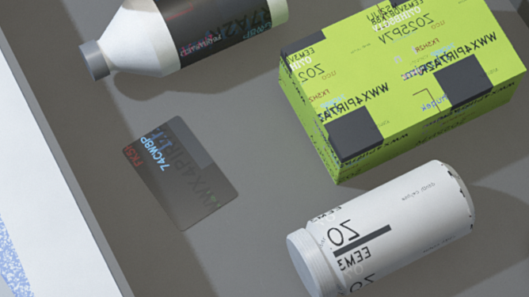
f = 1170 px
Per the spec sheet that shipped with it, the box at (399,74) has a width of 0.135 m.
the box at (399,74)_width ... 0.135 m
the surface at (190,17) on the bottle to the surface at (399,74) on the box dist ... 0.202 m
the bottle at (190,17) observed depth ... 1.085 m
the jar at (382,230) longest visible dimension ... 0.167 m
